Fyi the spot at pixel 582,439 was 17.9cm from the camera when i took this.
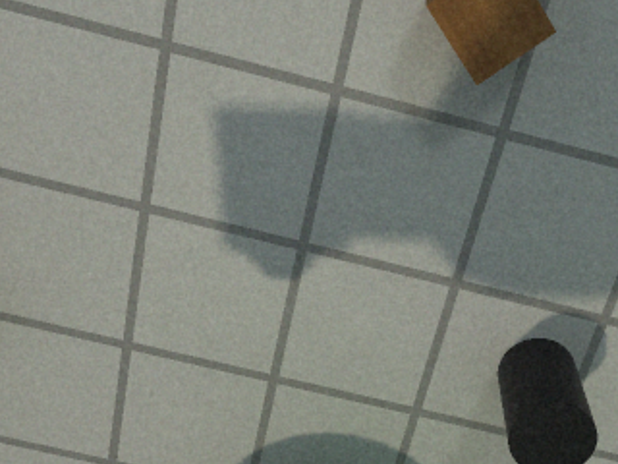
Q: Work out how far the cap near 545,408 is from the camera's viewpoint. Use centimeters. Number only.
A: 17.7
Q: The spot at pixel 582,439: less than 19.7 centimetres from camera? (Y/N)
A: Y
